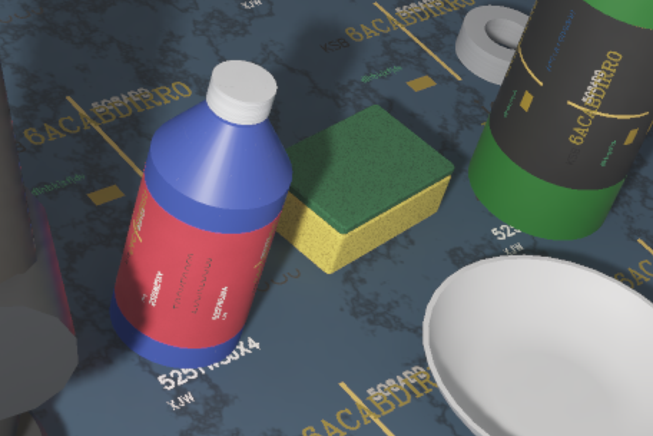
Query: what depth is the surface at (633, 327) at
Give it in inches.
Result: 38.6 in
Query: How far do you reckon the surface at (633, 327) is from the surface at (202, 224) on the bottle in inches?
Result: 10.7 in
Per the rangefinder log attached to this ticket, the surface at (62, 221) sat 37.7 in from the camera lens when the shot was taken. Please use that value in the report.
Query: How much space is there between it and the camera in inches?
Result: 37.7 in
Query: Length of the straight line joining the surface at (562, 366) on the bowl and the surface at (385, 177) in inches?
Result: 5.6 in
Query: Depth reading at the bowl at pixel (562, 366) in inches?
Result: 38.1 in
